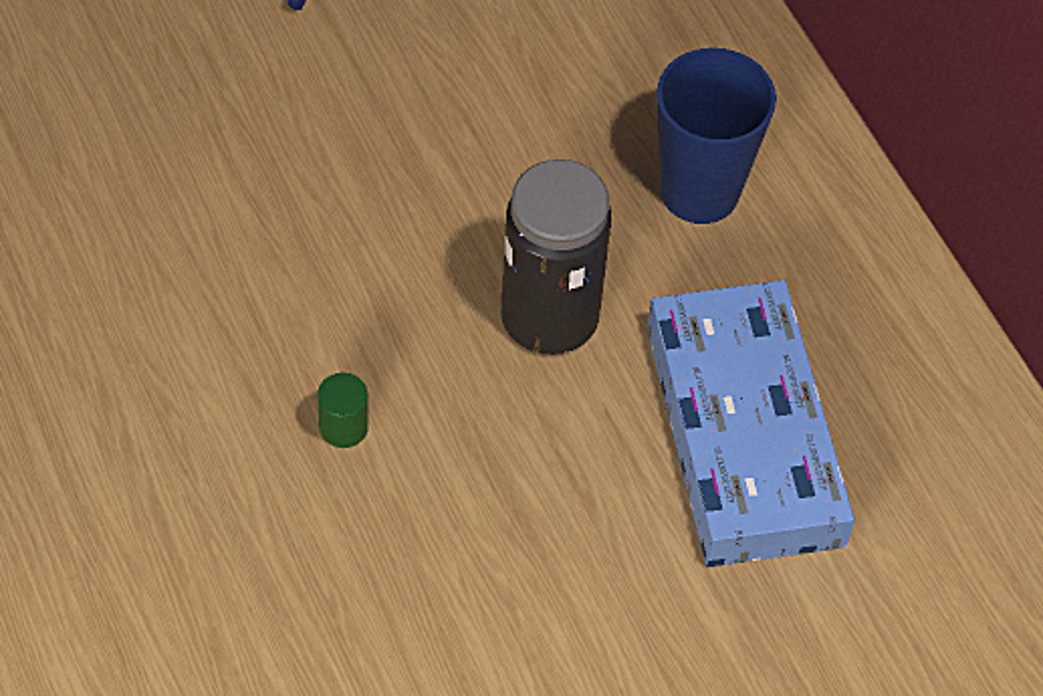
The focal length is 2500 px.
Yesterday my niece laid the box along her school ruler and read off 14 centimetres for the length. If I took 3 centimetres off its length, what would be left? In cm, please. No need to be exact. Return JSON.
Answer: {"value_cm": 11}
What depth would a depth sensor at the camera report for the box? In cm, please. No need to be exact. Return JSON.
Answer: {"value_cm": 121}
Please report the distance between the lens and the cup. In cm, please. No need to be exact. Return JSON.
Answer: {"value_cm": 130}
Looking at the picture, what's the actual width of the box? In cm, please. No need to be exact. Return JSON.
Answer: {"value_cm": 7}
